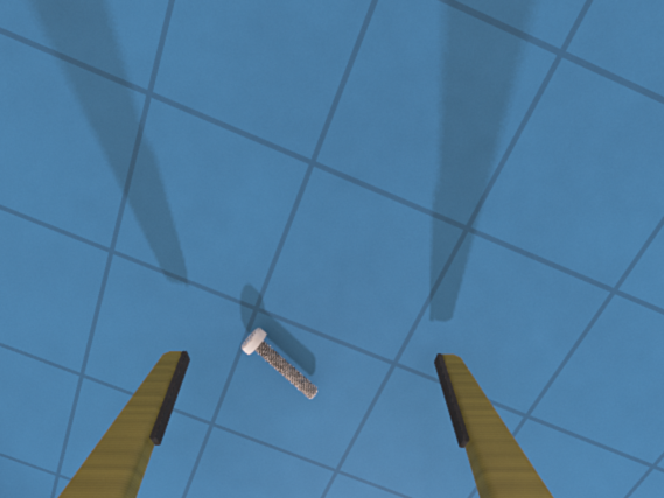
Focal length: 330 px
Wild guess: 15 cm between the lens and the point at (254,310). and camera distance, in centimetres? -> Approximately 11.9 cm
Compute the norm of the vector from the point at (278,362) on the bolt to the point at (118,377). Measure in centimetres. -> Approximately 6.7 cm
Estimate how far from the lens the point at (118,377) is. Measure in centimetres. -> Approximately 12.7 cm
